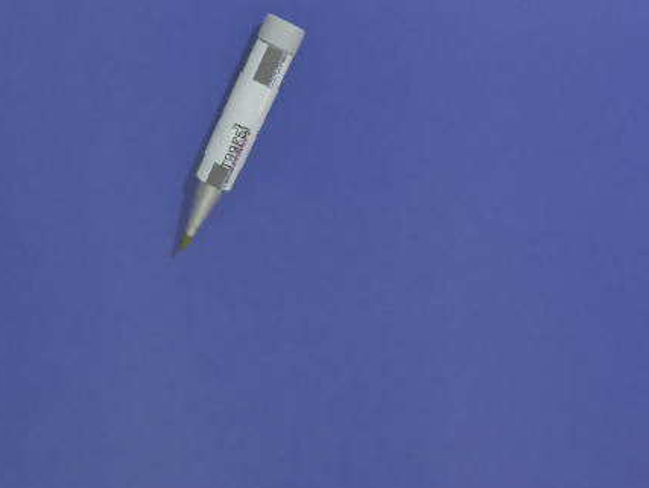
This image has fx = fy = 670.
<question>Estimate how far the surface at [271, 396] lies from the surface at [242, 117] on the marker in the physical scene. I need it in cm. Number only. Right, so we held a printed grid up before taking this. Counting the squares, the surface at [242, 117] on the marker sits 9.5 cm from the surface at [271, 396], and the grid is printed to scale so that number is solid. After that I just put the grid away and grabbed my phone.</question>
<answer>9.5</answer>
